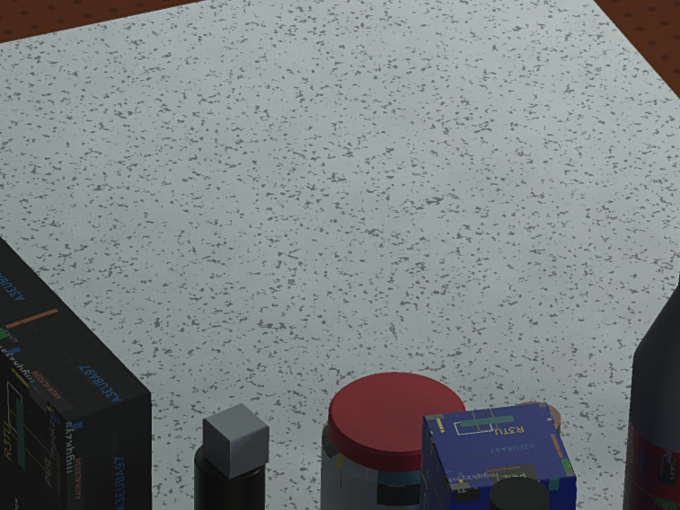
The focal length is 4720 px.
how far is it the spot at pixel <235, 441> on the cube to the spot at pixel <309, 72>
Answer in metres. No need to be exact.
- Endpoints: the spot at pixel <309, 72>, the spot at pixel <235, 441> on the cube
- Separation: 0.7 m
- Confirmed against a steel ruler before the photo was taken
0.7 m
